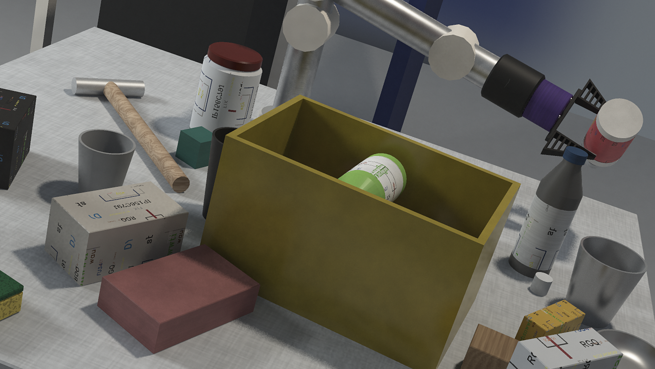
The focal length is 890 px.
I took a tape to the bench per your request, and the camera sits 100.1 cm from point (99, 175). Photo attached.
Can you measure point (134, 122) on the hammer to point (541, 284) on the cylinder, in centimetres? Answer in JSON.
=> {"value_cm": 57.4}
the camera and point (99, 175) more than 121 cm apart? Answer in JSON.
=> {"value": false}
